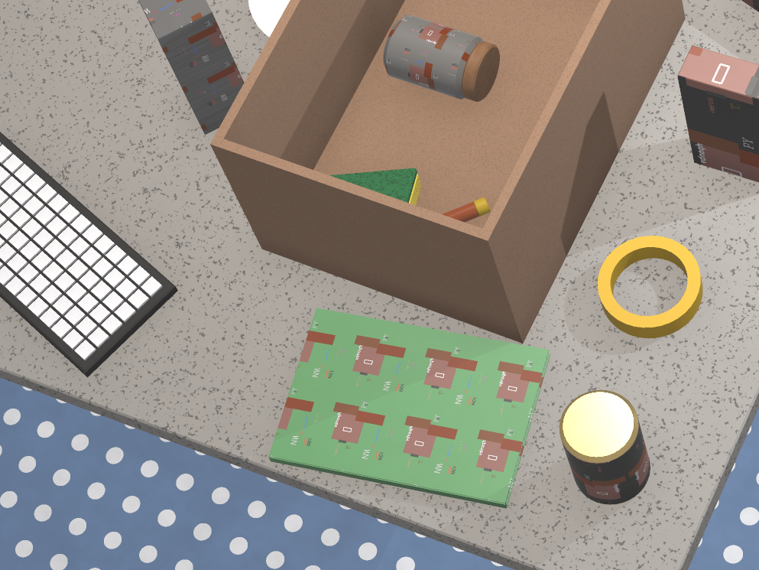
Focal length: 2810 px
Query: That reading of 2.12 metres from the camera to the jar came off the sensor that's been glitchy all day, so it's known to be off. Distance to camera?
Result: ~2.88 metres
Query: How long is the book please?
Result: ~0.25 metres
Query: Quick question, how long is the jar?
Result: ~0.12 metres
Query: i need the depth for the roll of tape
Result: ~2.78 metres
